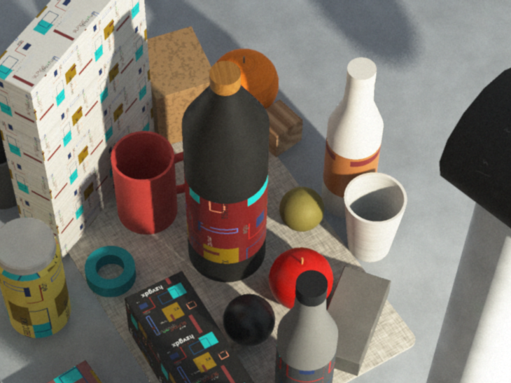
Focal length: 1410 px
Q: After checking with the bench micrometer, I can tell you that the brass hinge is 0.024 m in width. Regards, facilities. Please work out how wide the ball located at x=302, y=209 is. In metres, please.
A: About 0.05 m
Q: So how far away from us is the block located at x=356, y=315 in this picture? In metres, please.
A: About 1.52 m
